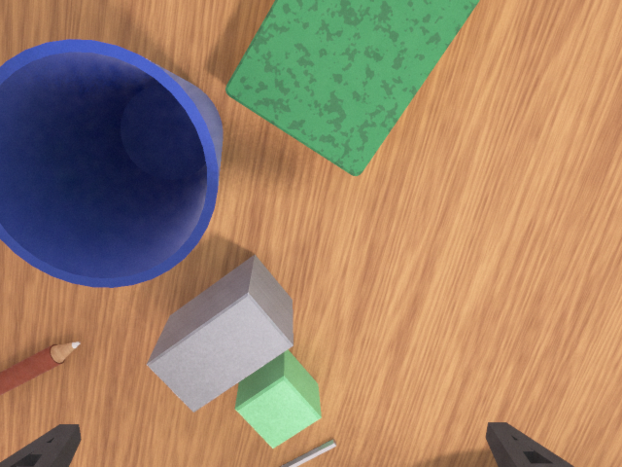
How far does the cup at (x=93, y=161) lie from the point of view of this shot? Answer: 0.193 m, roughly.
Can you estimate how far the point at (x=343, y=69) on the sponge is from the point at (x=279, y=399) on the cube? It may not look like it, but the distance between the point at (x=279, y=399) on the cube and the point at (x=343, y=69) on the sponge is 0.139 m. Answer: I get 0.139 m.
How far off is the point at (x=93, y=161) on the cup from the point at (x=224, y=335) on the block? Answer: It comes to 0.08 m.
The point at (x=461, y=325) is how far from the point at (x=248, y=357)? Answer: 0.108 m
